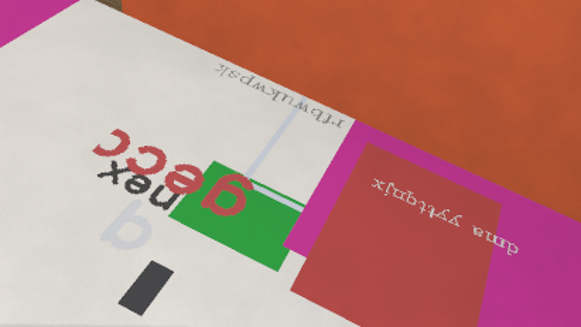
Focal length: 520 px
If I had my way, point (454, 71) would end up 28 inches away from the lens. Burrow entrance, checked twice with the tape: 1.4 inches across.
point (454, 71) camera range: 23 inches
